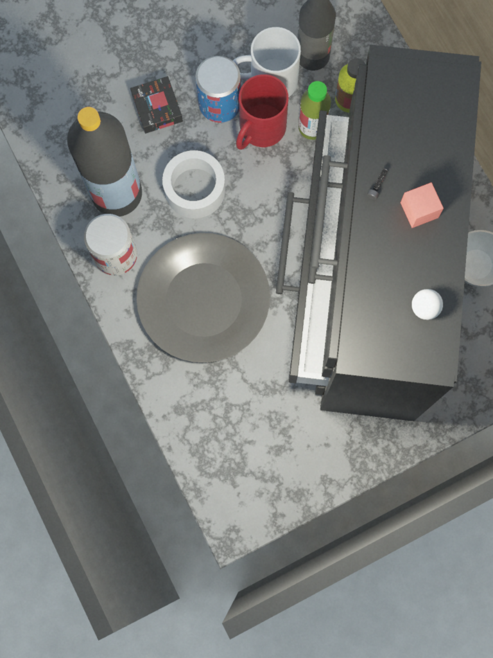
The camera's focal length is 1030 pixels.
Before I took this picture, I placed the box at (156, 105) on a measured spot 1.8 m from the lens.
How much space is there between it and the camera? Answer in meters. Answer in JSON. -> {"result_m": 1.8}
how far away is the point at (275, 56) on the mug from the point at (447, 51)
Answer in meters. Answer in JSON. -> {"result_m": 0.5}
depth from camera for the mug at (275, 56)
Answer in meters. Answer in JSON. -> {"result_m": 1.8}
